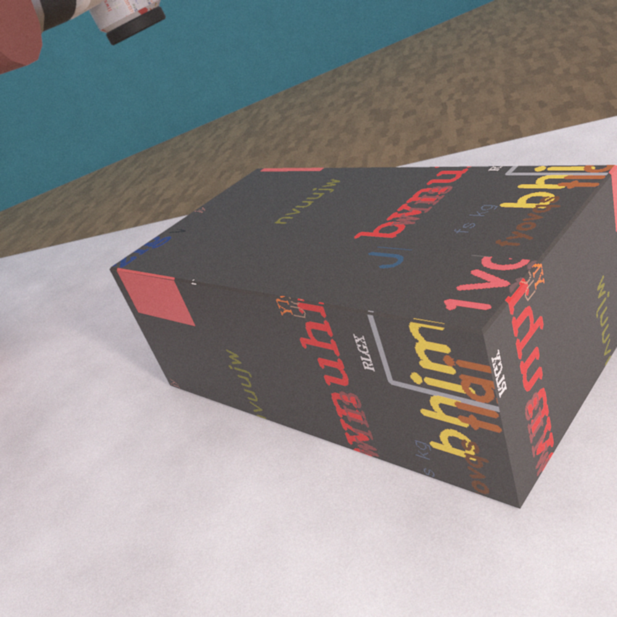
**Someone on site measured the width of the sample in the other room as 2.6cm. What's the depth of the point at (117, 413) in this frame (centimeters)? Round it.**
Around 30cm.

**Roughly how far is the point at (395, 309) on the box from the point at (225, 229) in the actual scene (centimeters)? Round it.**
Around 11cm.

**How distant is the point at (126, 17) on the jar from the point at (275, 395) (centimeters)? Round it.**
Around 63cm.

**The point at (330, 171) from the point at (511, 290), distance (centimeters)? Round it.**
Around 14cm.

